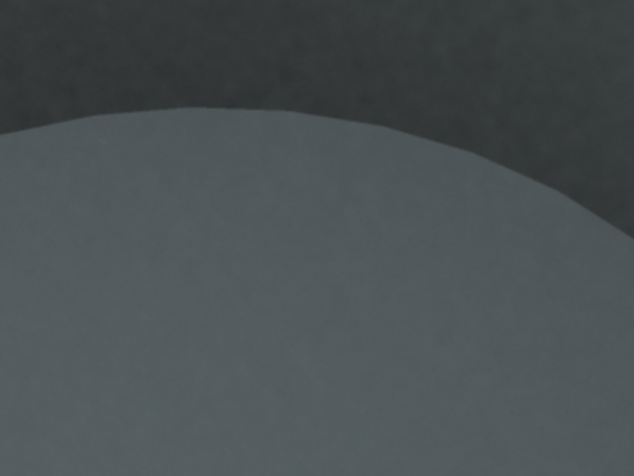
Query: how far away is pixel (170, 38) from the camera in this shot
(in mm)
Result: 537 mm
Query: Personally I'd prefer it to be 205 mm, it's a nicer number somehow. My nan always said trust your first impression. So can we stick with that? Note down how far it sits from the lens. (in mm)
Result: 537 mm
